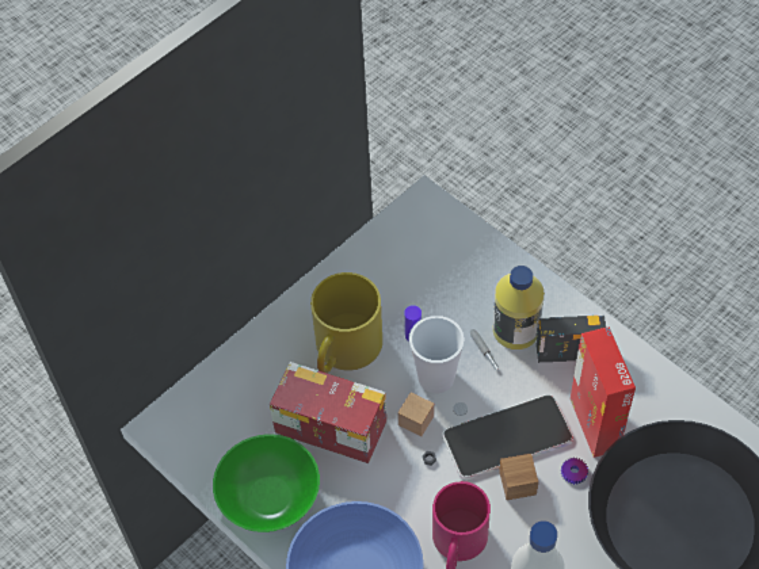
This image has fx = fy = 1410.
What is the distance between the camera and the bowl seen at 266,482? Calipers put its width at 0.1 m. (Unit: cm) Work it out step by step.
Physical span = 10.0 cm, as given
Edges: (213, 482), (319, 482)
Span in the image = 319 - 213 = 106 px
Depth = focal length * physical span / span in the image = 1410 * 10.0 / 106 = 133.0 cm
